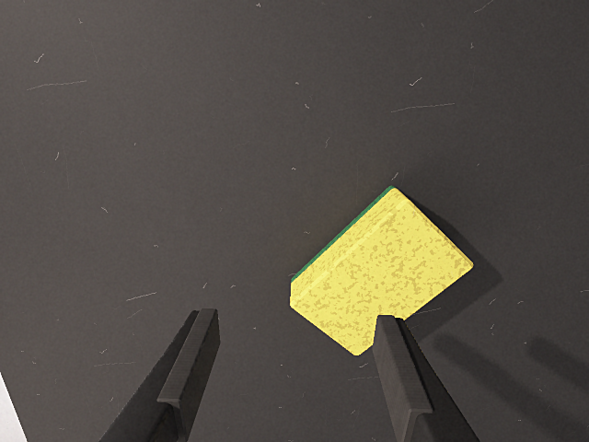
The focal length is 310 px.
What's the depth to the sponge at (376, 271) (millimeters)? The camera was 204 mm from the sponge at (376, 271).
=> 204
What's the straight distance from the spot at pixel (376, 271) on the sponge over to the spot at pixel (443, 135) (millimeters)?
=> 100
